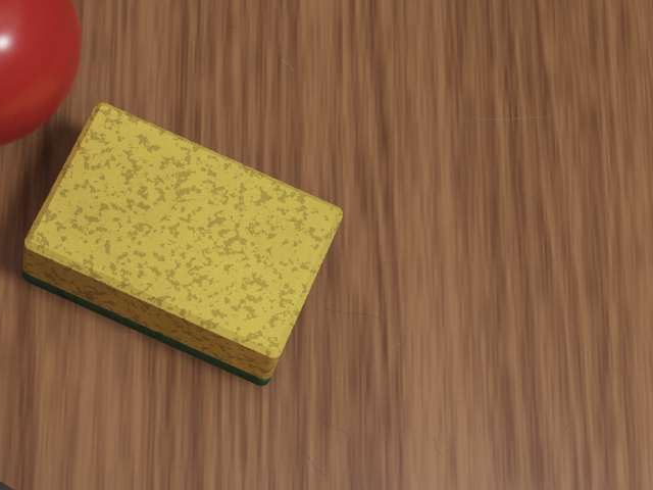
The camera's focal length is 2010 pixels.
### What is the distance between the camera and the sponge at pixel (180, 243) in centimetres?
63cm.

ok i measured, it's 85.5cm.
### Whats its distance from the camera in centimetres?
85.5cm.

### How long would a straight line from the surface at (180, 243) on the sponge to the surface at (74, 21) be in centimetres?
10.6cm.

